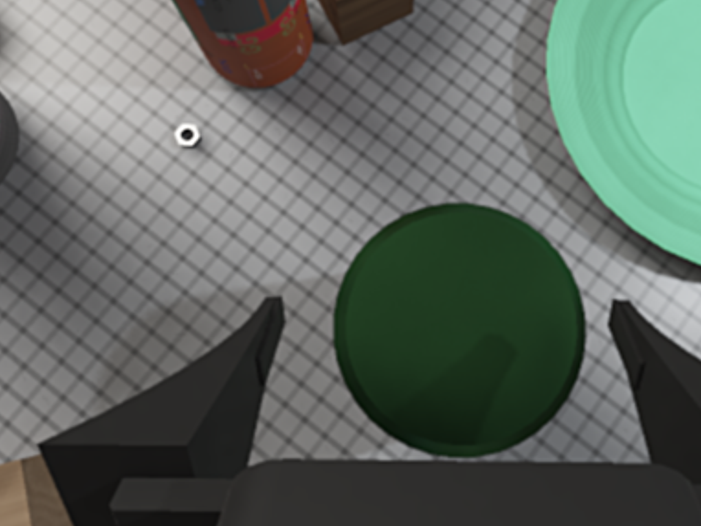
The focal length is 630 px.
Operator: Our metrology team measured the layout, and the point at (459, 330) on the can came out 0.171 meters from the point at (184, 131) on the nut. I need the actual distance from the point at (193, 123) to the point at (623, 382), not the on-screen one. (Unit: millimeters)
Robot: Straight line: 214 mm.
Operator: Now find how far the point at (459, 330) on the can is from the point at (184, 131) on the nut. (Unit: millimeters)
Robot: I get 171 mm.
